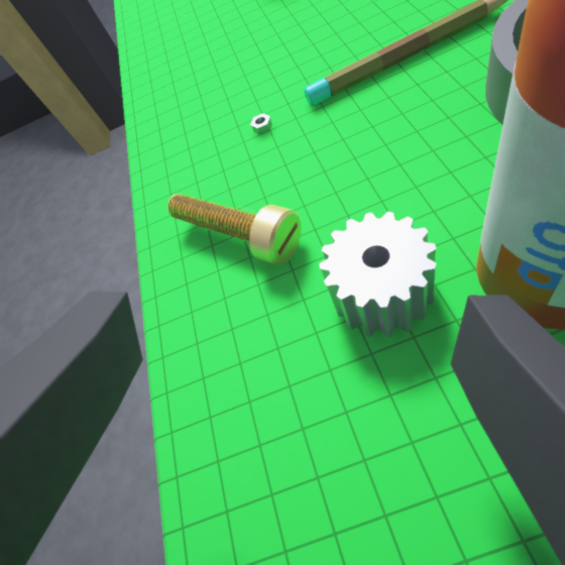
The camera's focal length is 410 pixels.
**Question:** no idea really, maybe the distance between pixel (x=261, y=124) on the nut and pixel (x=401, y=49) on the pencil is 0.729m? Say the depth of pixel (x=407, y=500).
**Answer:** about 0.116m

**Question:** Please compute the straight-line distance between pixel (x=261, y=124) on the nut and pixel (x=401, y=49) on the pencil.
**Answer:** about 0.081m

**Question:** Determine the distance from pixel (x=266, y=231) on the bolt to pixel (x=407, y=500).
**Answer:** about 0.099m

